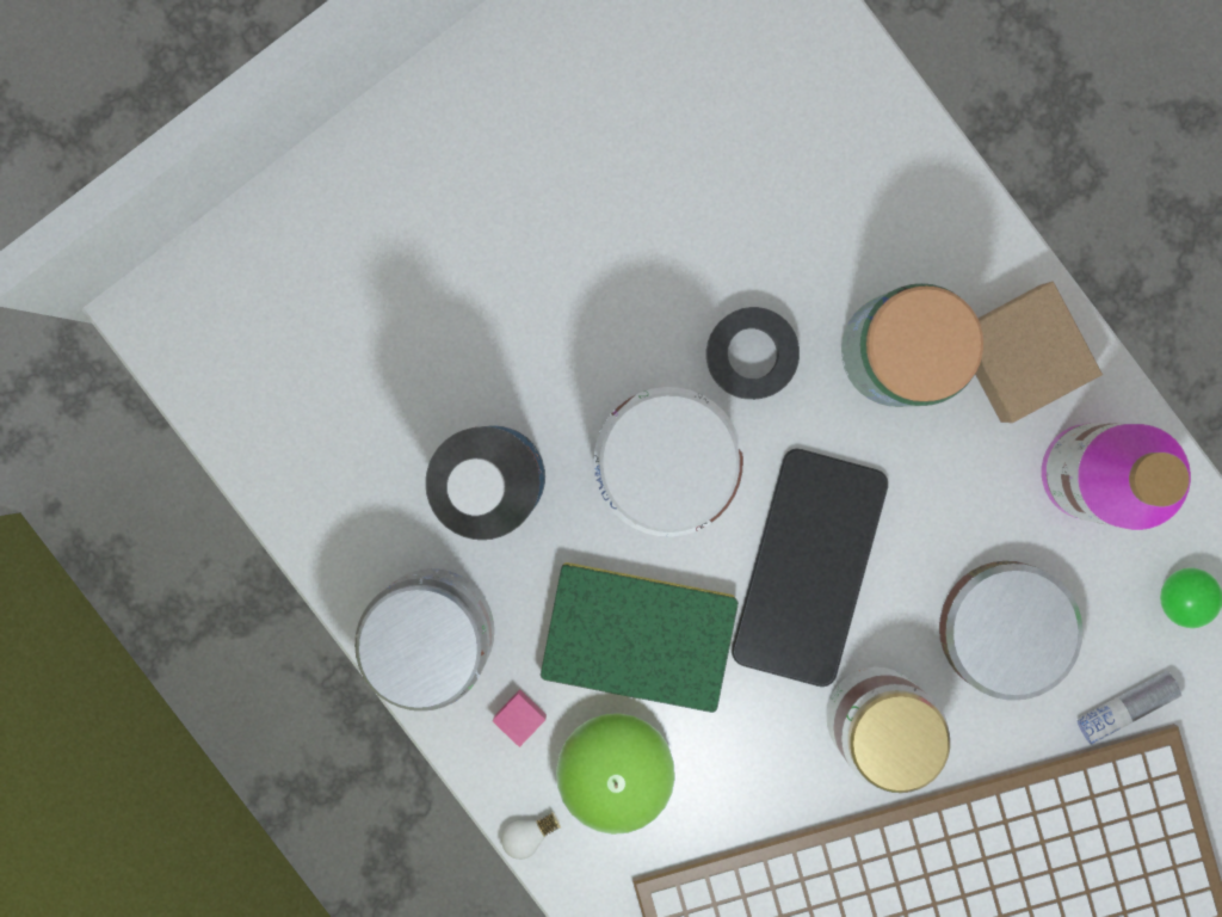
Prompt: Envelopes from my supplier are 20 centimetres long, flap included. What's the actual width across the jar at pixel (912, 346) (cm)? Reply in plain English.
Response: 6.9 centimetres or so.

